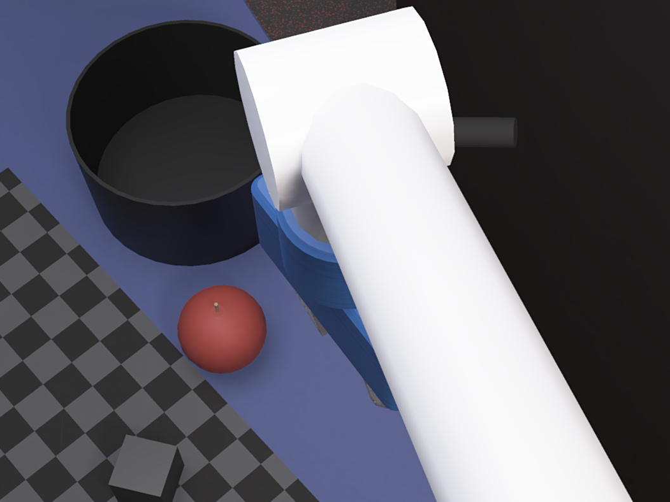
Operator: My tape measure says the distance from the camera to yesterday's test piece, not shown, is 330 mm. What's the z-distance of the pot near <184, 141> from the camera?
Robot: 1080 mm
